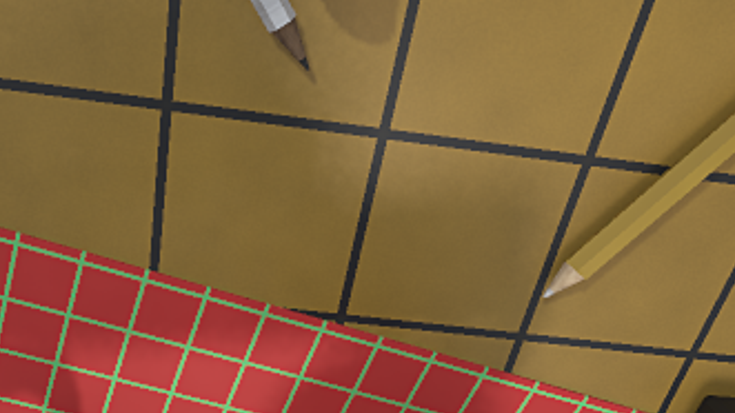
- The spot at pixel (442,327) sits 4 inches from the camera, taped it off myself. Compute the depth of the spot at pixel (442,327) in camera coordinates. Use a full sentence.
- The z-distance from the camera to the spot at pixel (442,327) is 4 inches.
